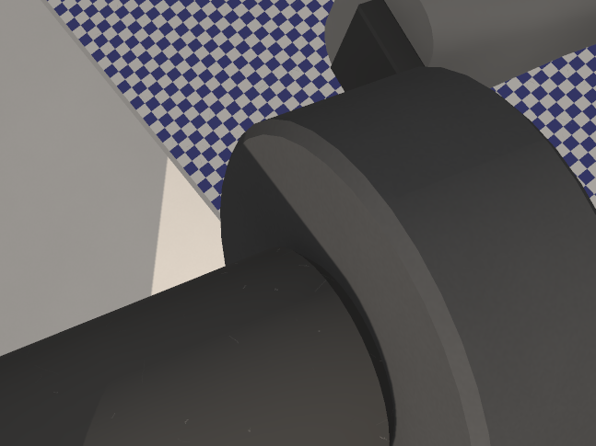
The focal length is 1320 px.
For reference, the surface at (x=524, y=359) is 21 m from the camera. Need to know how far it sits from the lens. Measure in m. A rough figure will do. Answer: That 21 m doesn't fit this picture. I'd estimate 0.19 m.
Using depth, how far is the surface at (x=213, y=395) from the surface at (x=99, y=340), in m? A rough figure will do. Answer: 0.02 m.
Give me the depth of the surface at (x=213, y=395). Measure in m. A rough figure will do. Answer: 0.19 m.
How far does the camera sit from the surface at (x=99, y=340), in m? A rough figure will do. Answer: 0.2 m.
